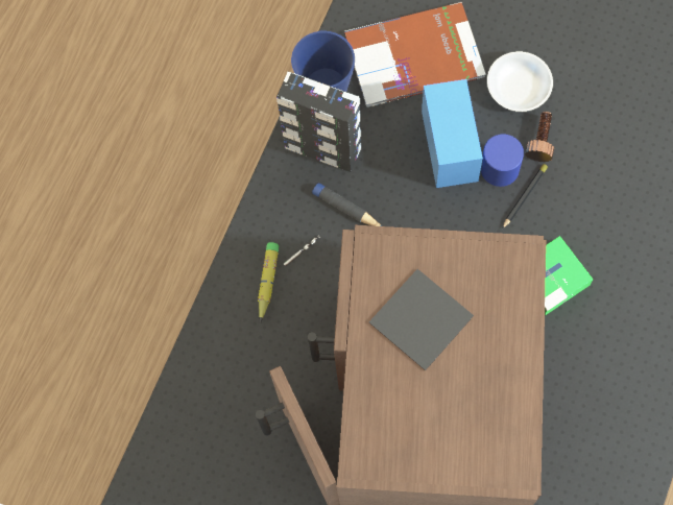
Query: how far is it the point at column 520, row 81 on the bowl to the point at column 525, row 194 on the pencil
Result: 0.17 meters.
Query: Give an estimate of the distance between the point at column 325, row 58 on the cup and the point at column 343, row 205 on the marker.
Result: 0.22 meters.
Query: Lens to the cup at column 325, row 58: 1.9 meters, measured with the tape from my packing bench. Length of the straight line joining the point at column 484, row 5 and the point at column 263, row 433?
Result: 0.71 meters.
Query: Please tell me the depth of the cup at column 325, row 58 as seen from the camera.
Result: 1.9 meters.
